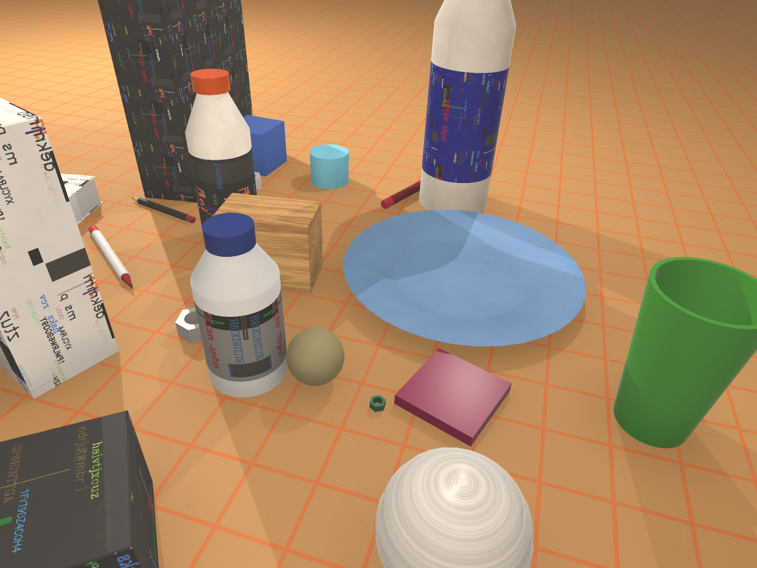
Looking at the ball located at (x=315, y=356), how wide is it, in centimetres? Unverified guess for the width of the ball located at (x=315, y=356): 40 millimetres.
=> The span of the ball located at (x=315, y=356) from edge to edge is 3.8 centimetres.
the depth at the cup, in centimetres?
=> Along the camera's viewing axis, the cup is 29.1 centimetres out.
